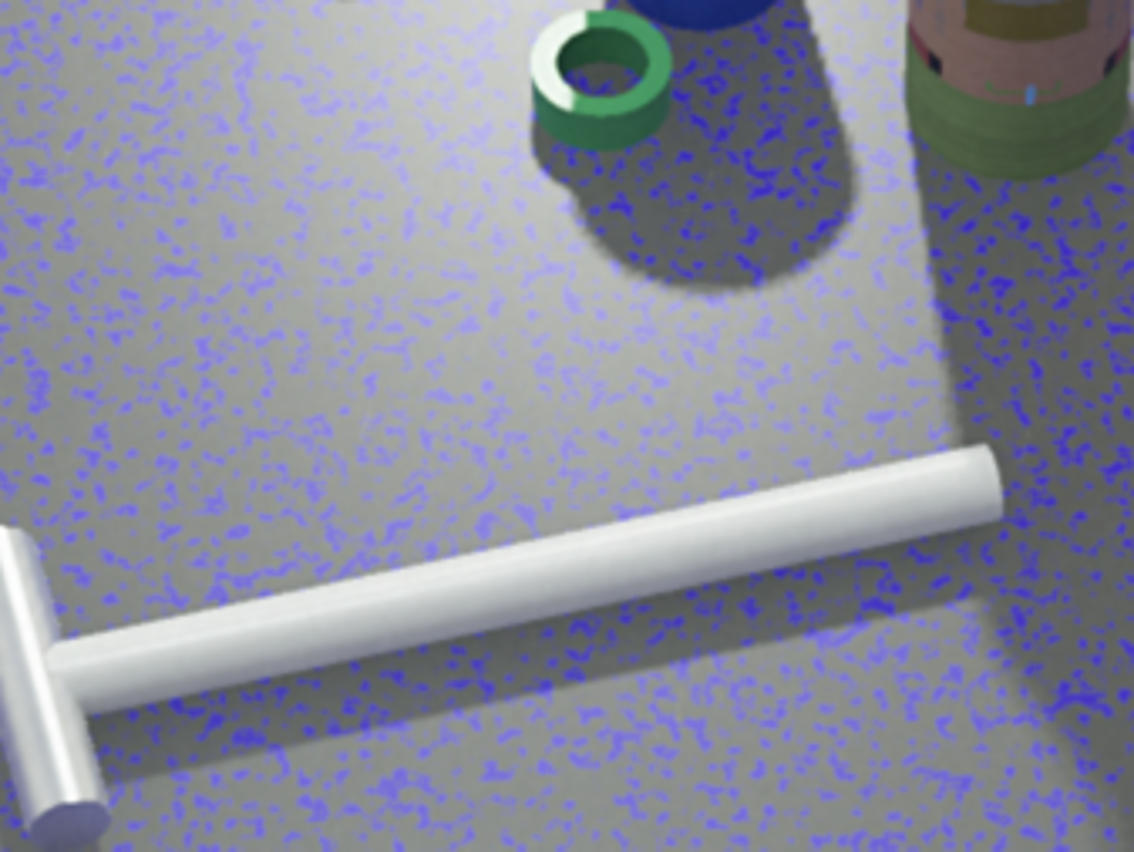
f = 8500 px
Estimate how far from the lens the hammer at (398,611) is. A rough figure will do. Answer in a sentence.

The depth is 2.7 metres.

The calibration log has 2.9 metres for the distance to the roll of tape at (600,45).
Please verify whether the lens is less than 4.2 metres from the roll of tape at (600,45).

Yes.

